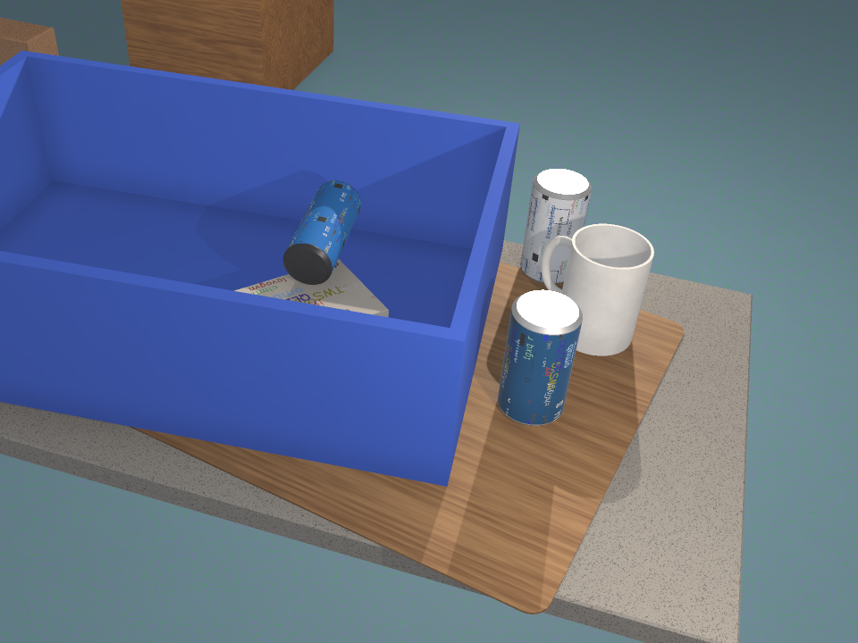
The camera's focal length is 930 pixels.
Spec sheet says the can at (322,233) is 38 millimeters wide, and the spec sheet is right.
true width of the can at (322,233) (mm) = 38
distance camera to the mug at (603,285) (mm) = 709
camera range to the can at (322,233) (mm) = 730
